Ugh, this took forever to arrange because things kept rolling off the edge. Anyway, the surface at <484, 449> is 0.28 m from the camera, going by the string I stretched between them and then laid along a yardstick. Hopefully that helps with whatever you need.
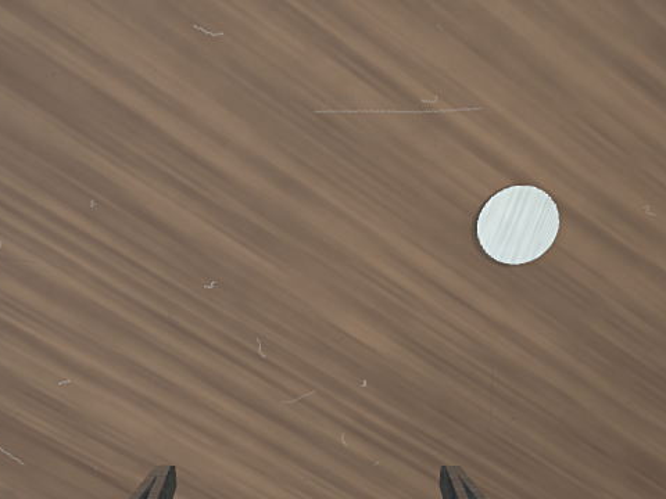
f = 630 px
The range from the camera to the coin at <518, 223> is 0.246 m.
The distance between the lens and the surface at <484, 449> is 0.28 m.
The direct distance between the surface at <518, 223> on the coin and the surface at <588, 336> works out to 0.061 m.
